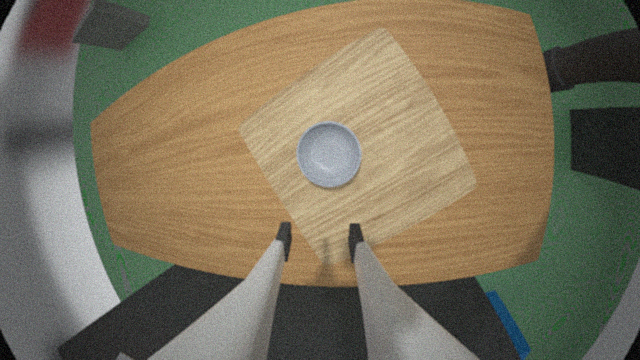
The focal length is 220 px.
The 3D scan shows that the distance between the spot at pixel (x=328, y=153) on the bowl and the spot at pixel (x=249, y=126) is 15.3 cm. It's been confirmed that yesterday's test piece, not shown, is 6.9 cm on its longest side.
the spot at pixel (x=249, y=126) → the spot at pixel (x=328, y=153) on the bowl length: 15.3 cm
